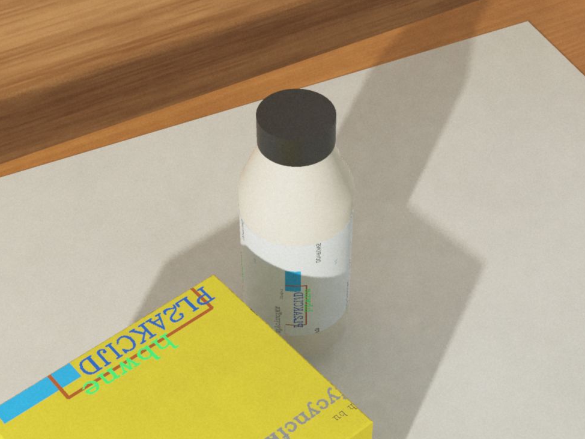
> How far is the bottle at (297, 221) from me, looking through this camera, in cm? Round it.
44
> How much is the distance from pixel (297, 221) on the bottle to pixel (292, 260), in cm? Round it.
2
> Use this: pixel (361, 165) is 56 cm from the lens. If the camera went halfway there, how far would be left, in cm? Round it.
28
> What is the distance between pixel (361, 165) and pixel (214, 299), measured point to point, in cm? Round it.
17
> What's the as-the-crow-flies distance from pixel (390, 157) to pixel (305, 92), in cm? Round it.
15
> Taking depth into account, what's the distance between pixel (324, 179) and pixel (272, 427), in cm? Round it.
10
